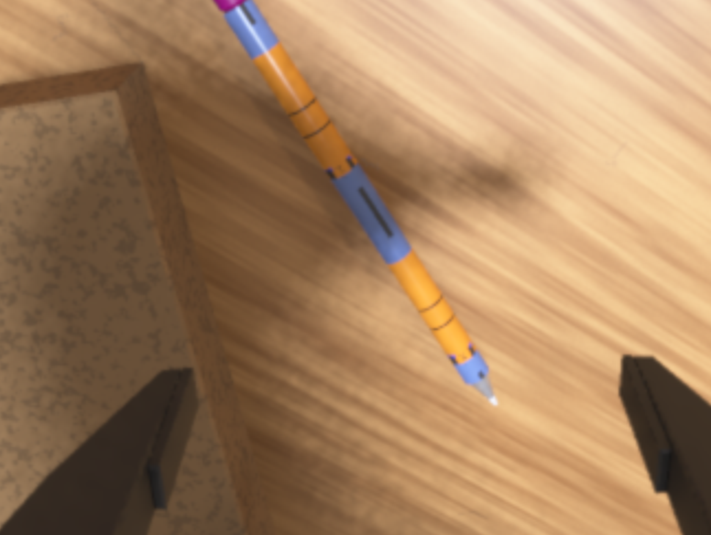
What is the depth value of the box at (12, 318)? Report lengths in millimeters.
Along the camera's viewing axis, the box at (12, 318) is 231 millimeters out.

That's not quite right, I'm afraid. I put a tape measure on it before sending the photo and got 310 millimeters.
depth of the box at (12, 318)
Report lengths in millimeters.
The box at (12, 318) is at a depth of 310 millimeters.

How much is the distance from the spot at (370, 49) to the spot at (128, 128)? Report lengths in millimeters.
A straight line from the spot at (370, 49) to the spot at (128, 128) would be 77 millimeters long.

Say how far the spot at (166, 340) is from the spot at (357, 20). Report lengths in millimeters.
Going straight from the spot at (166, 340) to the spot at (357, 20) covers 116 millimeters.

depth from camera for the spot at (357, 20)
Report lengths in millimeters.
The spot at (357, 20) sits 297 millimeters from the camera.

